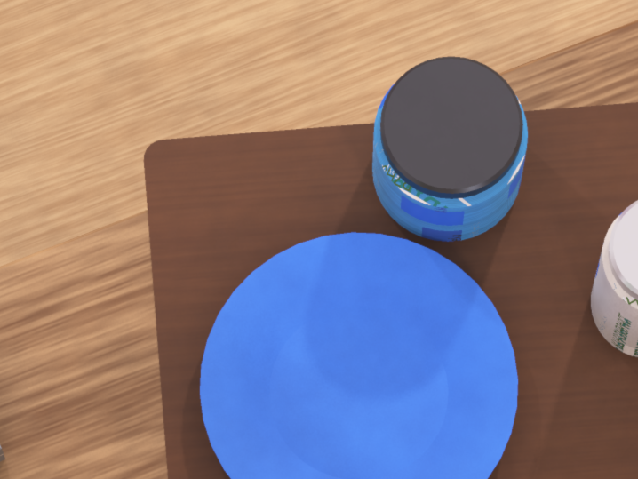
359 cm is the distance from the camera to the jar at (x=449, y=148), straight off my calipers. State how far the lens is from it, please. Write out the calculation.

Depth ≈ 359.0 cm, as given
Answer: 359.0 cm
